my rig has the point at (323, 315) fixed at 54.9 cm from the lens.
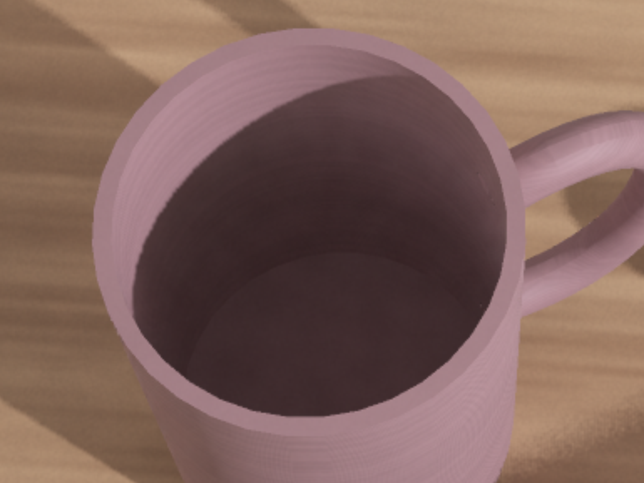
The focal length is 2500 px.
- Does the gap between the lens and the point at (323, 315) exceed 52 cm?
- yes
